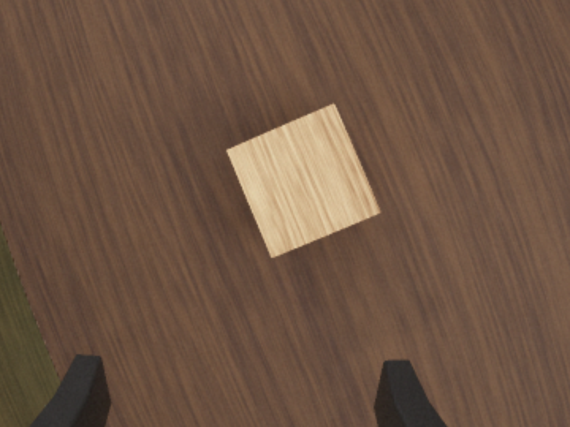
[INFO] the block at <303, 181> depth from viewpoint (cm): 23.8
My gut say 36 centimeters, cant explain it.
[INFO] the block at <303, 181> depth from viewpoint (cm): 23.8
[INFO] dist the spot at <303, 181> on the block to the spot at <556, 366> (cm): 17.6
